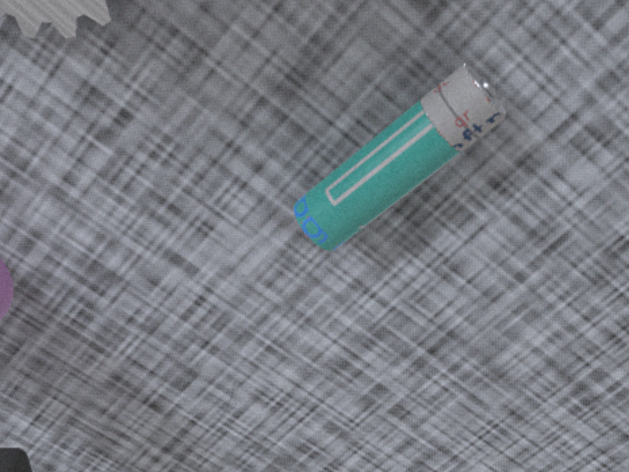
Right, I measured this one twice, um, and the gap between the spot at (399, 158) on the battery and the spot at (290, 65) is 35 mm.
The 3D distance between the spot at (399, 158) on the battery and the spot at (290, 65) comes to 35 mm.
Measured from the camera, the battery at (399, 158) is 180 mm away.
